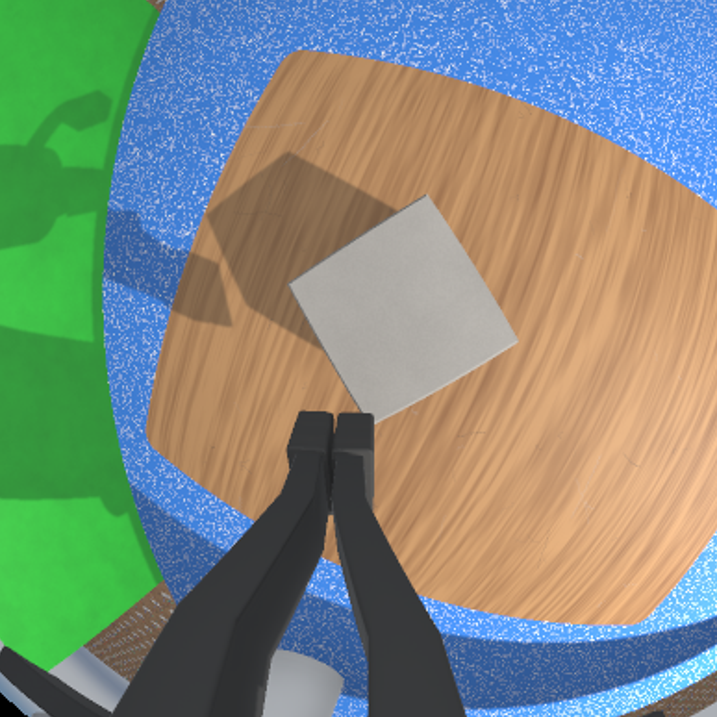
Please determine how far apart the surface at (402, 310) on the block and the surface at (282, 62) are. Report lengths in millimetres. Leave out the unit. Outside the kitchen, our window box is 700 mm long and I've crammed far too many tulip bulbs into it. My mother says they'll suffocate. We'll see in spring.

175

